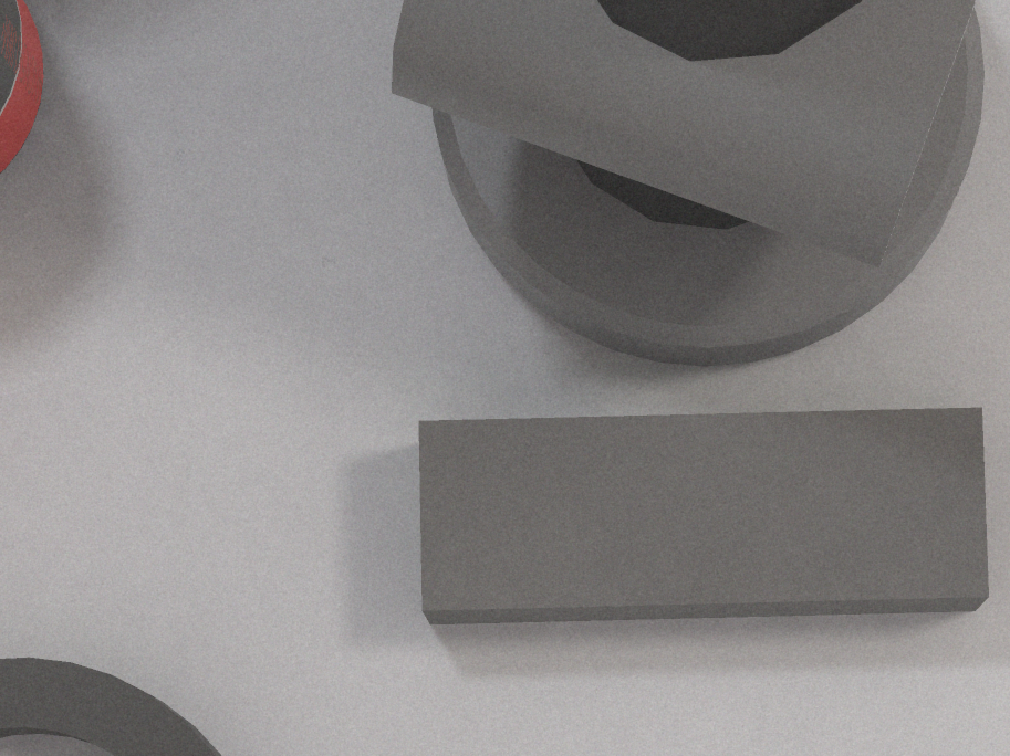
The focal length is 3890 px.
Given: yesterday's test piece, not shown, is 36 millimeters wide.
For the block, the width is 45 millimeters.
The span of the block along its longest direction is 123 millimeters.
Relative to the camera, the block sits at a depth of 849 millimeters.
